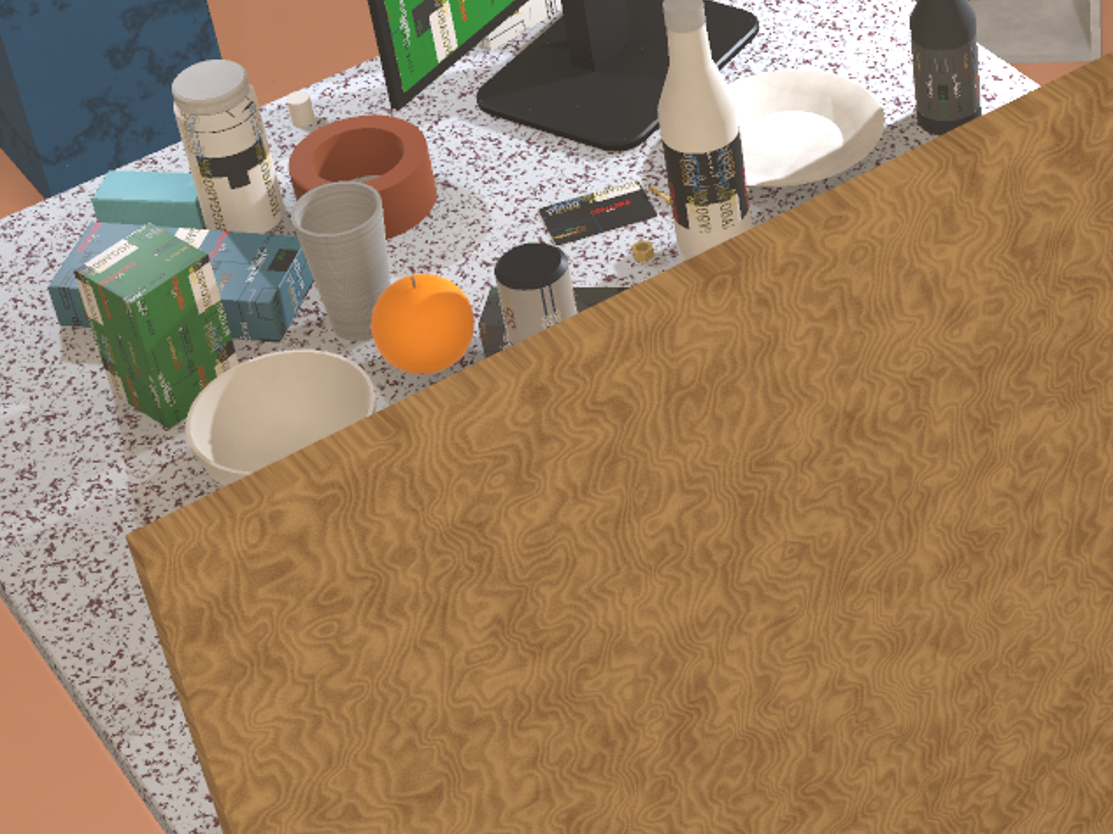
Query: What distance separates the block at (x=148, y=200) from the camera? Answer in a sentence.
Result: The depth of the block at (x=148, y=200) is 230 centimeters.
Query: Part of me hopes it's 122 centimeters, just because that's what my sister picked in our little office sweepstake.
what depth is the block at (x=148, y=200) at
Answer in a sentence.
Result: Along the camera's viewing axis, the block at (x=148, y=200) is 230 centimeters out.
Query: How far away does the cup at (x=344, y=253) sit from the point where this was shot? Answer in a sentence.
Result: The range from the camera to the cup at (x=344, y=253) is 212 centimeters.
